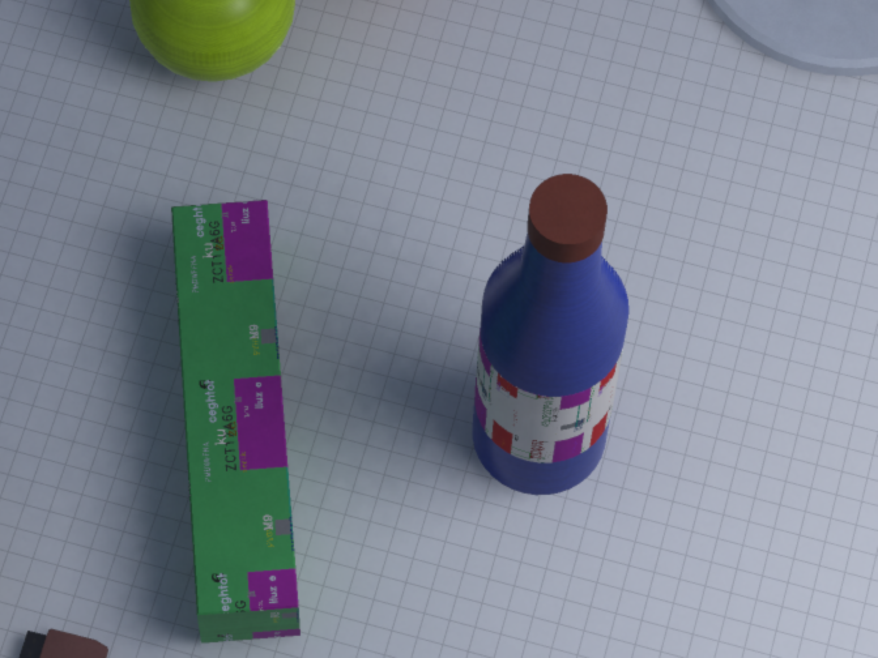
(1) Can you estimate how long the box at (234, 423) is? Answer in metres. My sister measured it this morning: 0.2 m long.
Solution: 0.2 m.
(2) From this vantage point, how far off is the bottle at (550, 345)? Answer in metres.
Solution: 1.32 m.
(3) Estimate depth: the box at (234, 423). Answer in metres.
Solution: 1.43 m.
